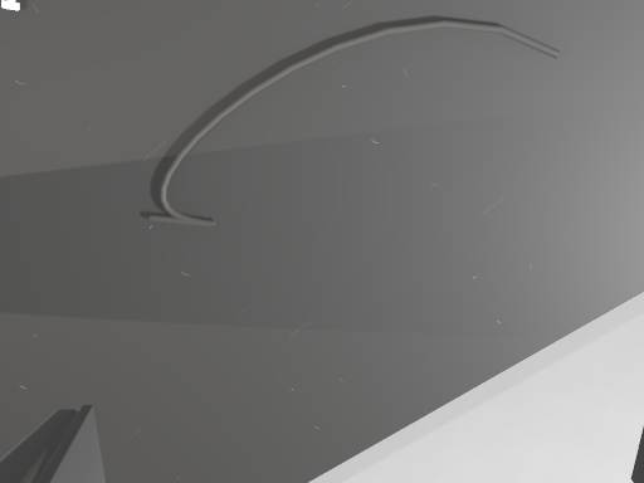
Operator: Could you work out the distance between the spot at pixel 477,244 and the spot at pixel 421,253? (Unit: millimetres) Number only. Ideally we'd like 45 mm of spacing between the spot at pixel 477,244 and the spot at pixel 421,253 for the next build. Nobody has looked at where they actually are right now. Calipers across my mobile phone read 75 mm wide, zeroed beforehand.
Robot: 39
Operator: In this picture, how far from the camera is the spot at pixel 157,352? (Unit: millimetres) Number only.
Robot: 446
